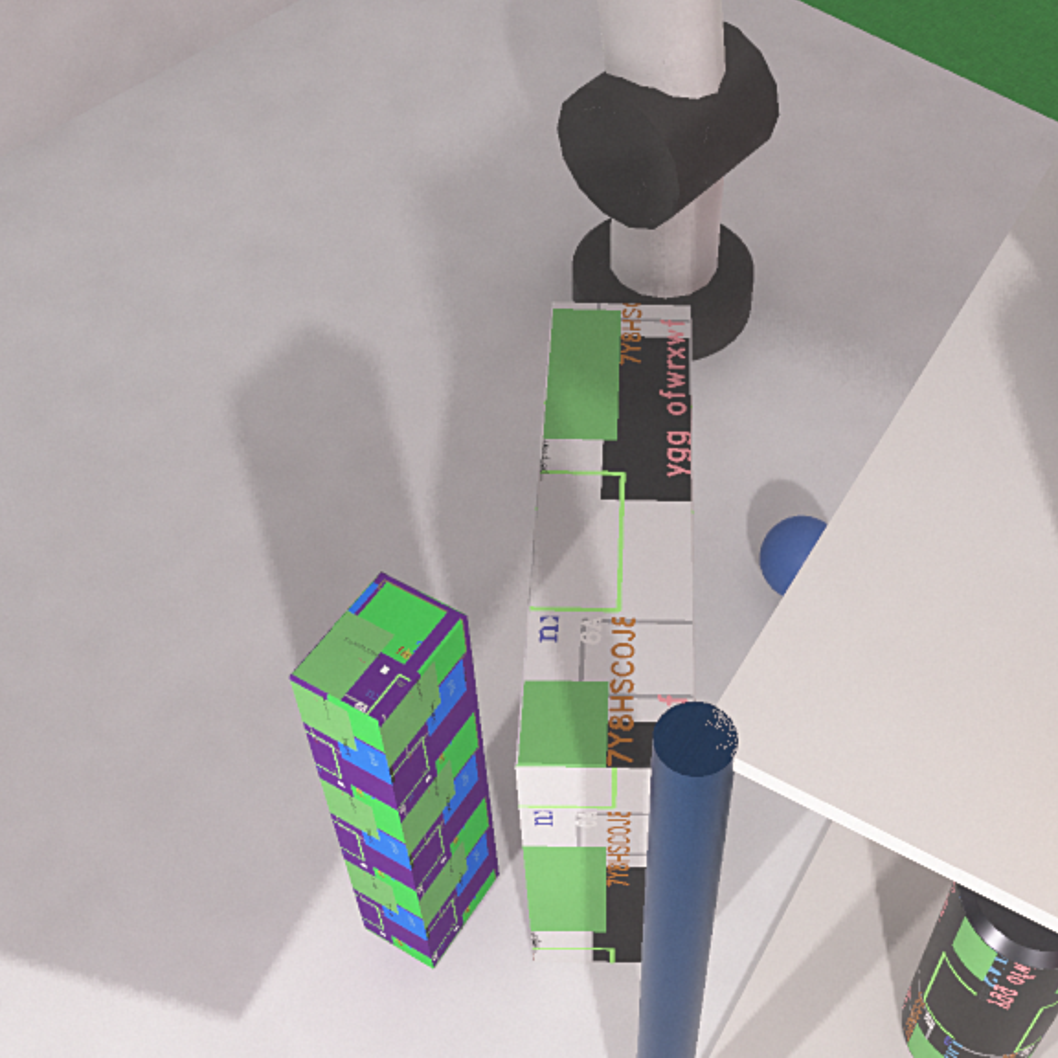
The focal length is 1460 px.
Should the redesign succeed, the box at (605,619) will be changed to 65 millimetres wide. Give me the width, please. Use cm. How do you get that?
Distance from the camera ≈ 52.1 cm
Opposite edges: (528, 627), (692, 640)
Span in pixels = √((692 - 528)² + (640 - 627)²) = 165 px
True span = distance from the camera × span in pixels / focal length = 52.1 × 165 / 1460 = 5.9 cm
